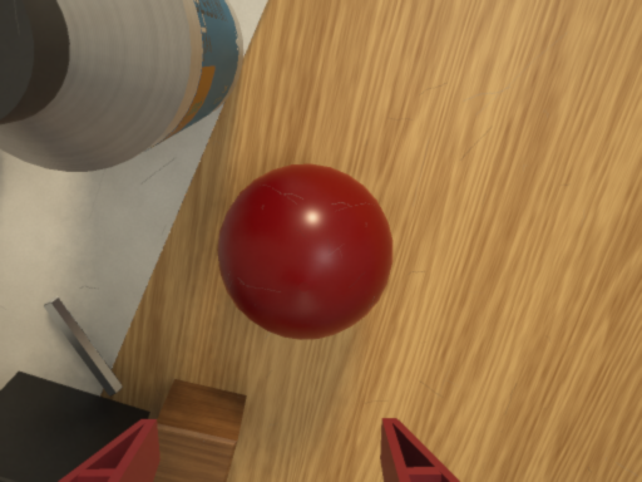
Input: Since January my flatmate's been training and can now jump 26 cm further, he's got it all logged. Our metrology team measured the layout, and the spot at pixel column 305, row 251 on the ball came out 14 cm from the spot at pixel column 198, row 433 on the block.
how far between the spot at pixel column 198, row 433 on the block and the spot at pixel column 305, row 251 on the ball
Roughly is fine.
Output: 14 cm
